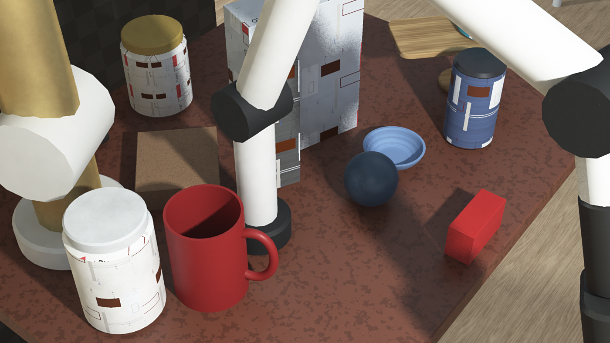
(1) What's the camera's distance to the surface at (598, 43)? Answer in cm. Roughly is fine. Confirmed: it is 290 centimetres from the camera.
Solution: 290
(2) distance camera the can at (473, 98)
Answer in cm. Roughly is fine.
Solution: 115
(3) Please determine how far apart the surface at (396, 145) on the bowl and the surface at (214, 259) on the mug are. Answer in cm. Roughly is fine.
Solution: 40
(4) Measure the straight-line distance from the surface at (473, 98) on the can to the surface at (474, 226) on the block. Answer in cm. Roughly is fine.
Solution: 21
